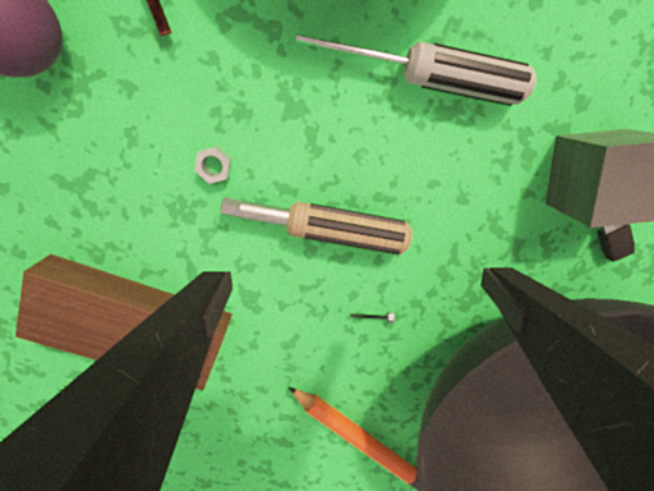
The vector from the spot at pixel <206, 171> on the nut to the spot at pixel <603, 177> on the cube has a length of 19 cm.
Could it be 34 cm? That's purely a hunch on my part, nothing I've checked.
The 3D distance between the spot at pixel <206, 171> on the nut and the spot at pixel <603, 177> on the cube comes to 19 cm.
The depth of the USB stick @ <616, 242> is 21 cm.
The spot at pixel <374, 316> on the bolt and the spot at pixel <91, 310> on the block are 16 cm apart.
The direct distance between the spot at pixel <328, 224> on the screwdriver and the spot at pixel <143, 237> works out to 11 cm.
